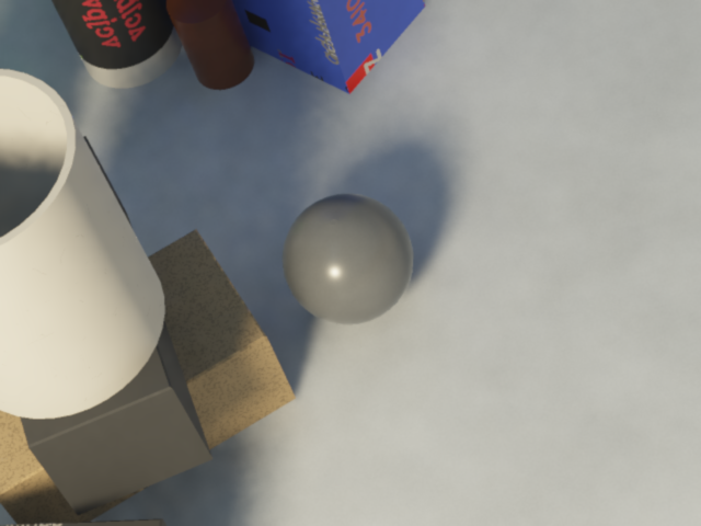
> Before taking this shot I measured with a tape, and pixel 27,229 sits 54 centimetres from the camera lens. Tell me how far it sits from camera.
That's 54 centimetres.
